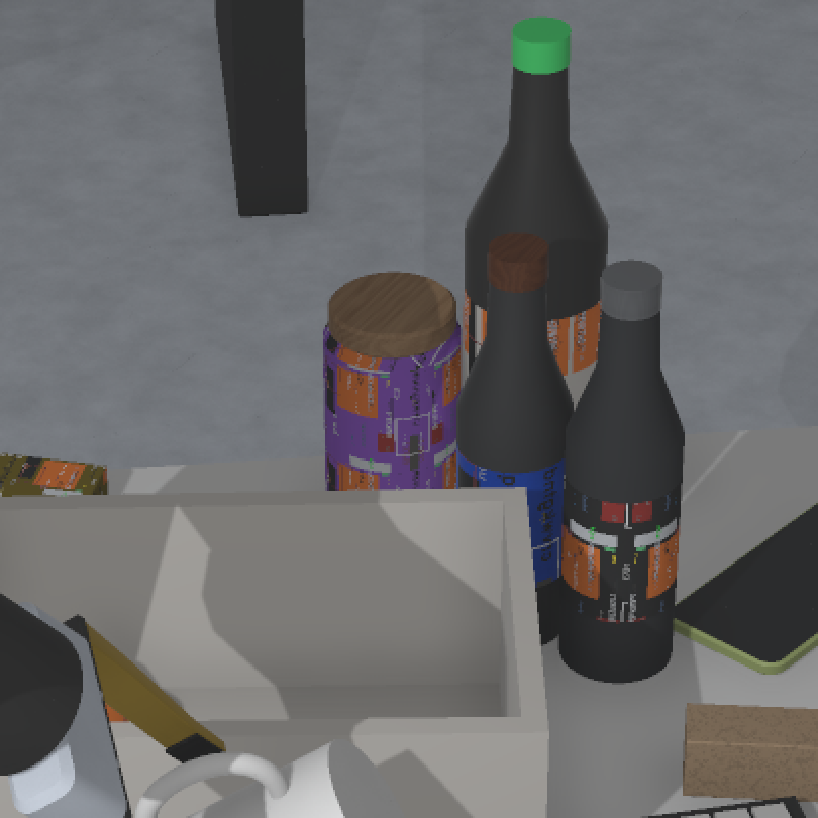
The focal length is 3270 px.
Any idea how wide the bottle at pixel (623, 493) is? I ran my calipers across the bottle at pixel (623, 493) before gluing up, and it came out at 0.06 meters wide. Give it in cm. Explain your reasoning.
Actual span ≈ 6.0 cm (as stated)
Answer: 6.0 cm
